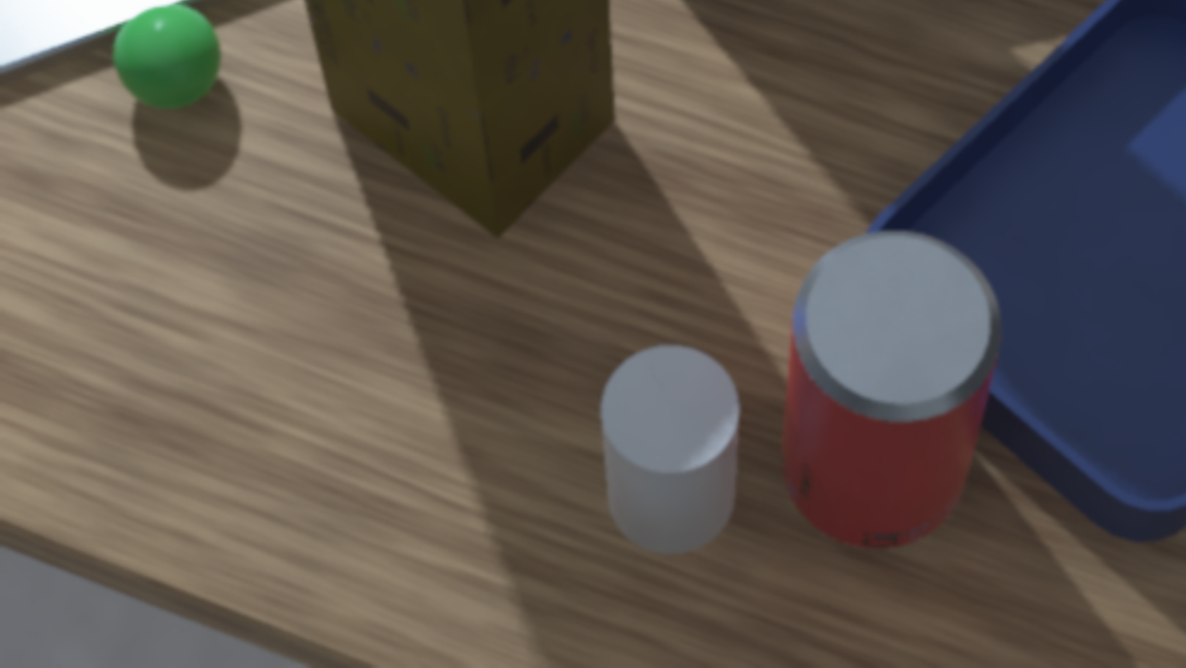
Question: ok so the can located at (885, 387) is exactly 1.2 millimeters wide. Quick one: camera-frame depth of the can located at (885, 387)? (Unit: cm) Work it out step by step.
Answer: 1.2 millimeters can't be right, so I'll go by the picture.
Physical size ≈ 6.3 cm
Edge pixels: (789, 382), (984, 398)
Size in pixels = √((984 - 789)² + (398 - 382)²) = 196 px
Focal length ≈ 2470 px
Depth = focal length · physical size / size in pixels = 2470 · 6.3 / 196 = 79.4 cm
